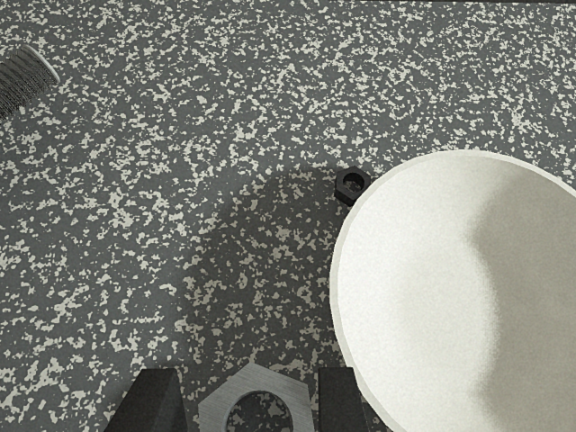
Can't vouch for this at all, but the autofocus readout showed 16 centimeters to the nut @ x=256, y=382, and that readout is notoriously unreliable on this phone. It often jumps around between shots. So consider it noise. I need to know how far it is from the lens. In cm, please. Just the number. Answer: 15.9
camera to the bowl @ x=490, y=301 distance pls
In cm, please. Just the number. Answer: 19.1
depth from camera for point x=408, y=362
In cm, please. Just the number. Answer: 17.9
